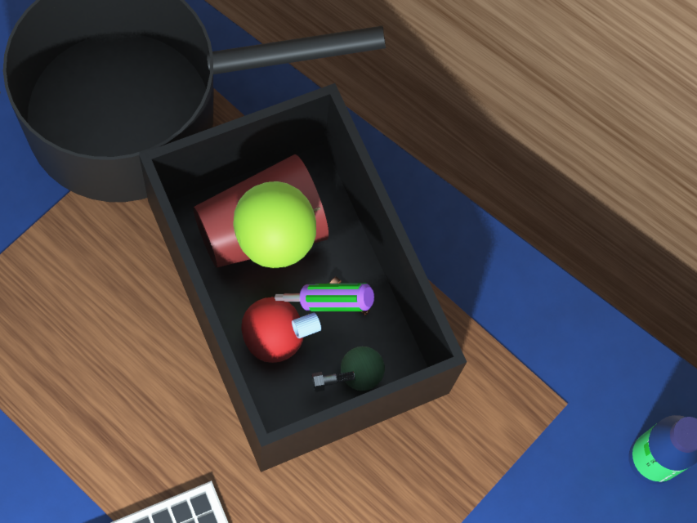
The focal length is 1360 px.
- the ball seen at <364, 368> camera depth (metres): 1.3
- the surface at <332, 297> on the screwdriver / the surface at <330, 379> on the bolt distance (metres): 0.09
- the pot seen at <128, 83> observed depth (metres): 1.43
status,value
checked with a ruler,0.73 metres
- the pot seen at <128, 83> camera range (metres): 0.73
